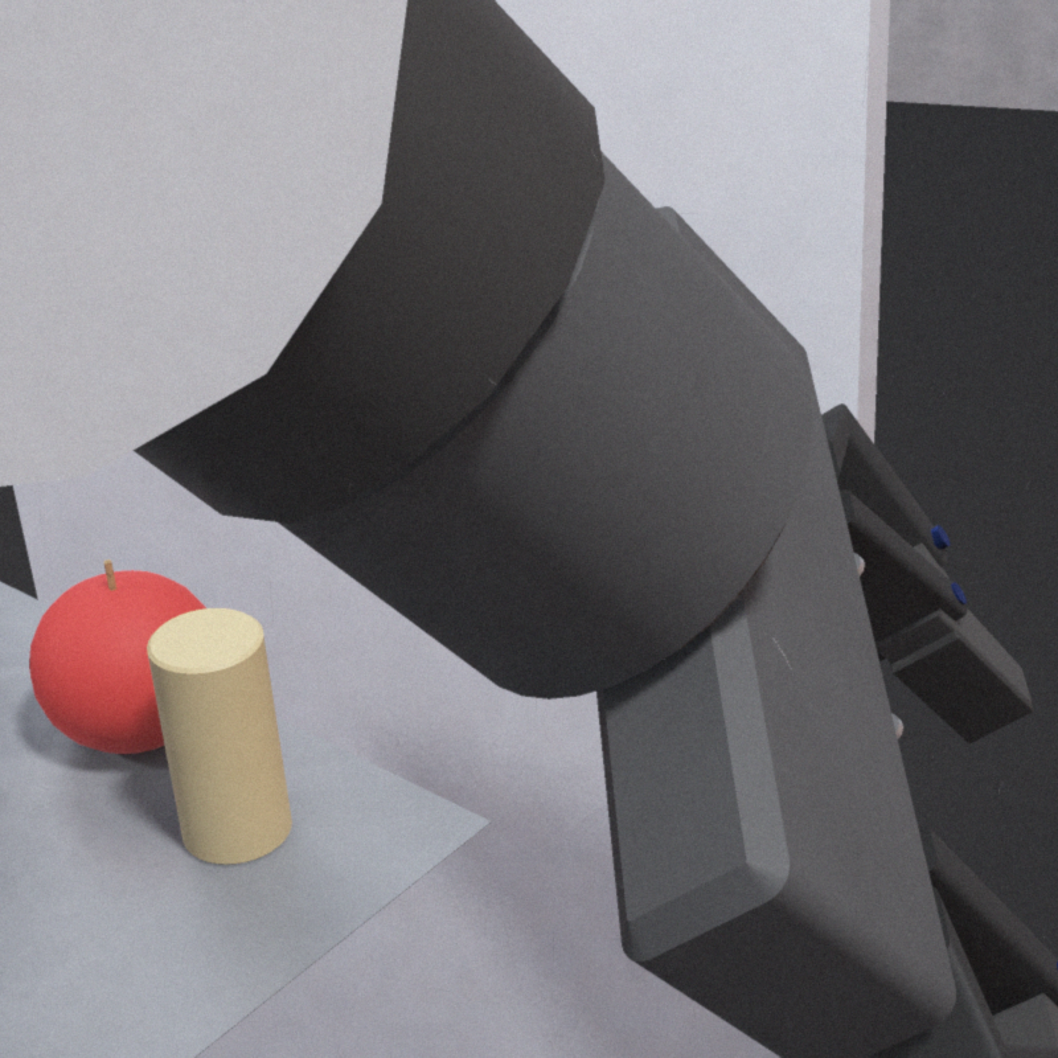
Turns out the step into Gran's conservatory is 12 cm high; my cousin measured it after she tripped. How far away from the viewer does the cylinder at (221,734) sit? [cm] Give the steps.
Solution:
Physical size ~ 3.2 cm
Endpoints: (165, 745), (276, 727)
Apparent size = sqrt((276 - 165)**2 + (745 - 727)**2) = 112 px
Focal length ~ 1970 px
Depth = focal length * physical size / apparent size = 1970 * 3.2 / 112 = 56.3 cm
